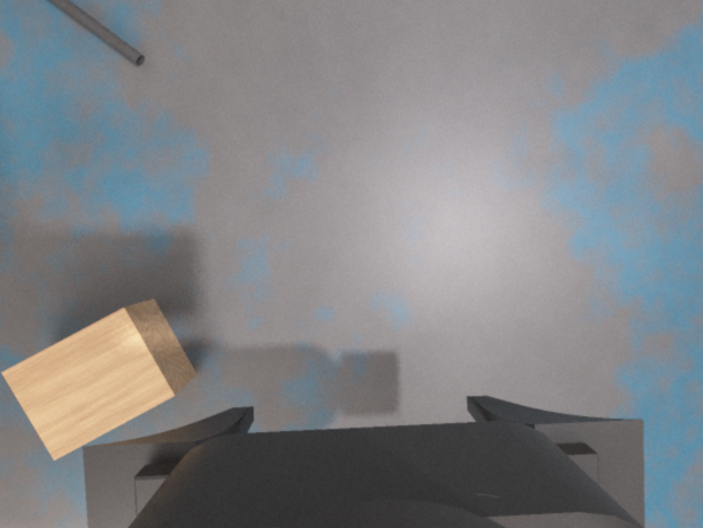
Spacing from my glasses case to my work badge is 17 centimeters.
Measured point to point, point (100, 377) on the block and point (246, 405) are 6.8 centimeters apart.
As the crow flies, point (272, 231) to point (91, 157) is 9.5 centimeters.
